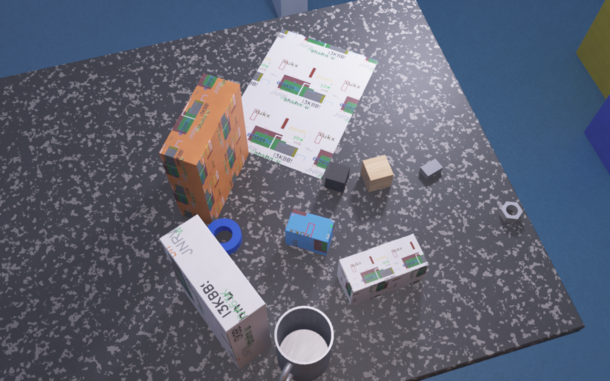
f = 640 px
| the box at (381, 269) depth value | 99 cm |
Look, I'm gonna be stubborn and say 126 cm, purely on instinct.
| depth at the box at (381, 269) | 99 cm |
